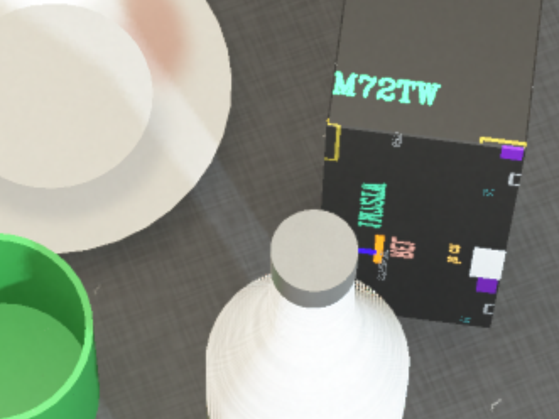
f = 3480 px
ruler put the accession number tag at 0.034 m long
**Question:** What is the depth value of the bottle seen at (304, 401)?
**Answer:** 1.26 m

